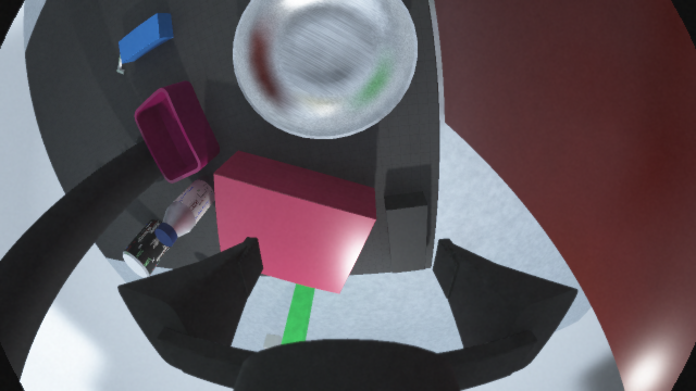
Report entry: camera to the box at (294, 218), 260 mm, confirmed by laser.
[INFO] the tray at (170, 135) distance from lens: 274 mm
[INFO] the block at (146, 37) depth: 171 mm
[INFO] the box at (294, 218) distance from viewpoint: 260 mm
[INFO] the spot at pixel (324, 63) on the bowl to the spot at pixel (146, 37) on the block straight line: 247 mm
